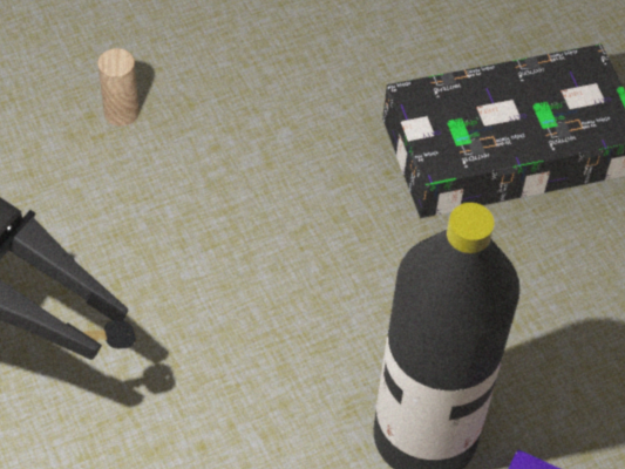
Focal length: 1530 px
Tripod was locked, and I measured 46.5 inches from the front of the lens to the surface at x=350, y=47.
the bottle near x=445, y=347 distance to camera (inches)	33
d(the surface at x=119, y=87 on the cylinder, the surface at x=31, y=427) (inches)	10.1
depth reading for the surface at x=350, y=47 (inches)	46.5
